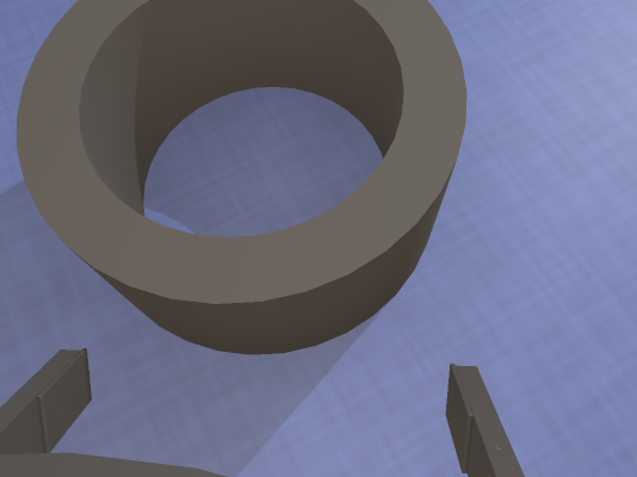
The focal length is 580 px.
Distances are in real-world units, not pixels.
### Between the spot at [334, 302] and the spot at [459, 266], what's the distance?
5.3 centimeters

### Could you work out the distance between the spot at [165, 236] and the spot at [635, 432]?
12.6 centimeters

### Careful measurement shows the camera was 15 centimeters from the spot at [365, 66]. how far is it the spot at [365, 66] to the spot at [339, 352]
7.4 centimeters

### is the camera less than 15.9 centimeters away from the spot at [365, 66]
Yes

